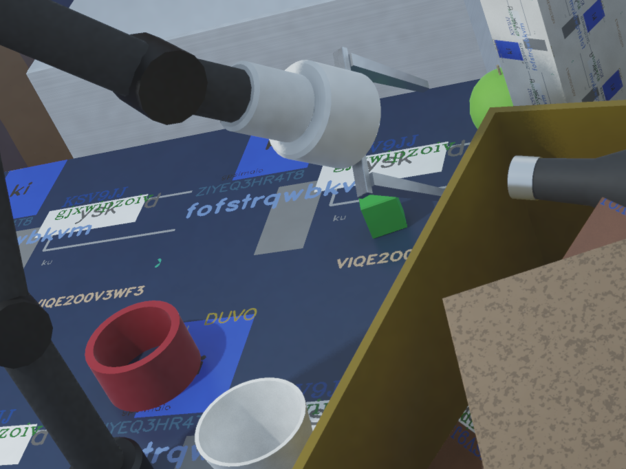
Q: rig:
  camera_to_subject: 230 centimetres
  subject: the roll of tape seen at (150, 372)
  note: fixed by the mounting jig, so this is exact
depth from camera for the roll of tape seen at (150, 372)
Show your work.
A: Depth ~ 230.0 cm, as given
Answer: 230.0 cm
